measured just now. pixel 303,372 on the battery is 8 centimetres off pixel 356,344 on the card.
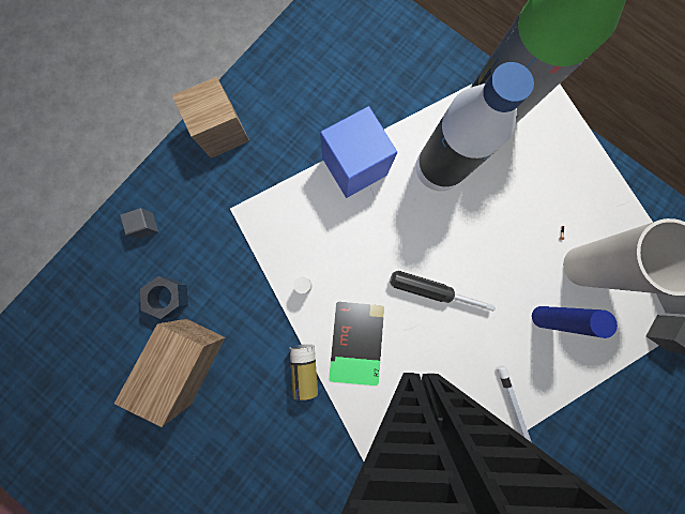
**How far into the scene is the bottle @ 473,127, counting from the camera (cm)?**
29.7

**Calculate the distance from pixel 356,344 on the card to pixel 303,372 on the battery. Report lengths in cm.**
8

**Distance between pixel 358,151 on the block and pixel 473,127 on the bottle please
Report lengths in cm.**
12.8

